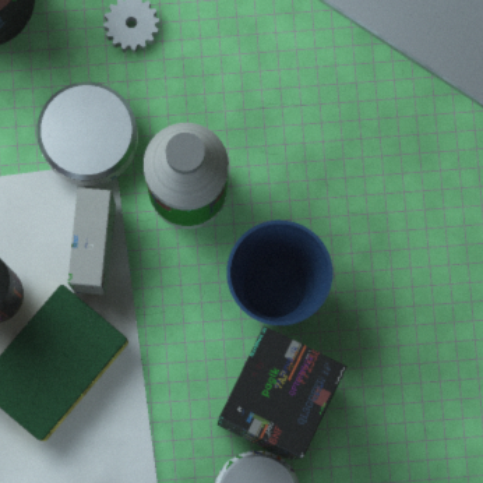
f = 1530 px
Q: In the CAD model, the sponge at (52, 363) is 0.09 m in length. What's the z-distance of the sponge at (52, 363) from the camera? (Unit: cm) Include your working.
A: Actual span = 9.0 cm (given)
Opposite edges: (8, 415), (96, 311)
Span in the image = sqrt((96 - 8)^2 + (415 - 311)^2) = 136 px
Distance from the camera = focal length * actual span / span in the image = 1530 * 9.0 / 136 = 101.2 cm
